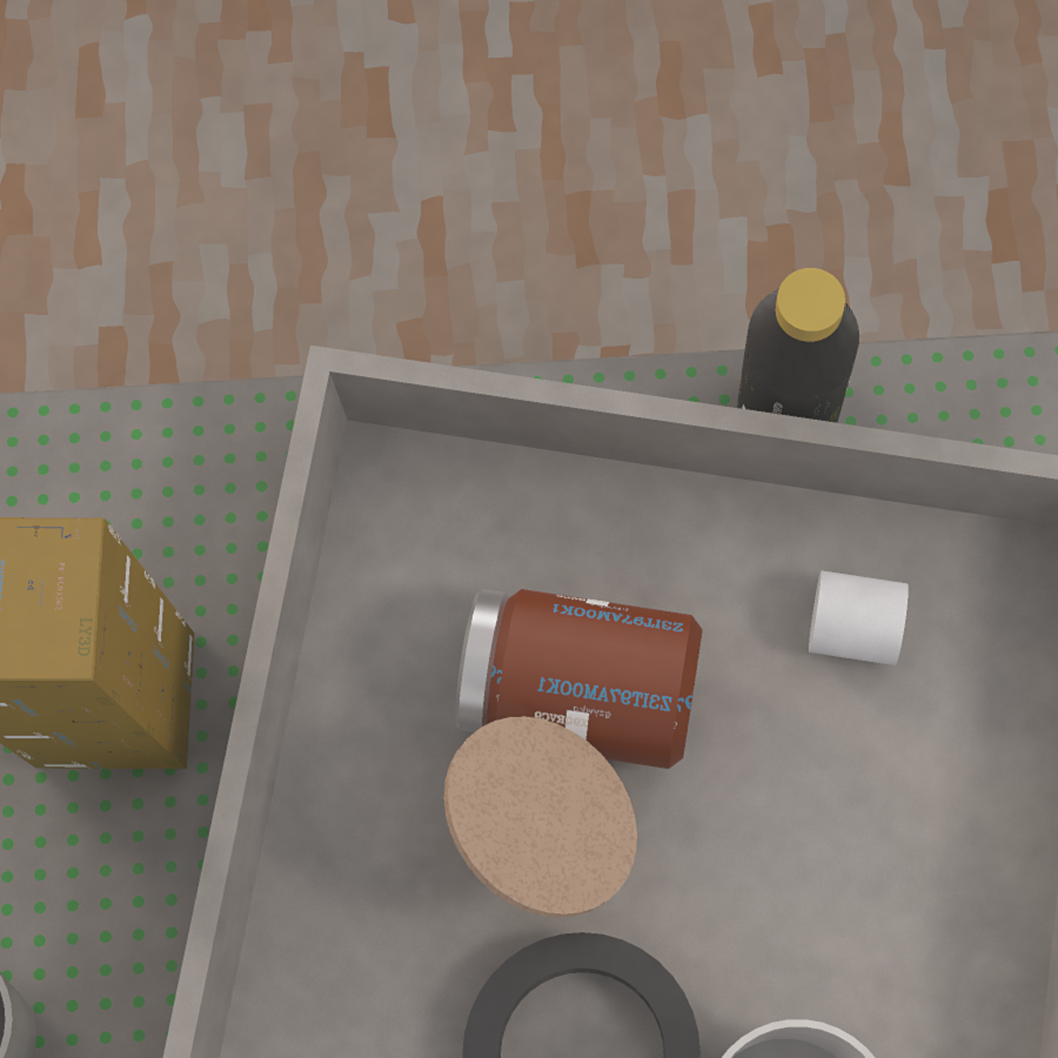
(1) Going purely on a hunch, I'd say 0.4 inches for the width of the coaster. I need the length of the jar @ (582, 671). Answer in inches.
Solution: Around 4.2 inches.
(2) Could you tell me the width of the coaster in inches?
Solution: Around 3.7 inches.
